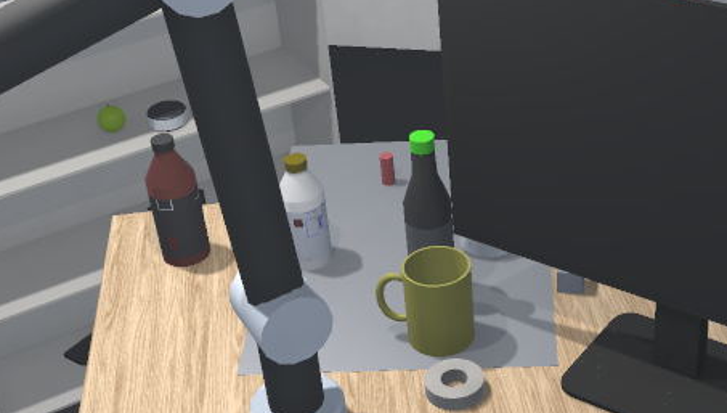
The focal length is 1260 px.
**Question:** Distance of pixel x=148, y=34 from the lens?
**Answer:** about 285.5 cm

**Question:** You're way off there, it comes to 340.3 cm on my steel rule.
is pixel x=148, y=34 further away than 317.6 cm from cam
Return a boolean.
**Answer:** true

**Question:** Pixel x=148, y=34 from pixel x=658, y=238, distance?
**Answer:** about 209.3 cm

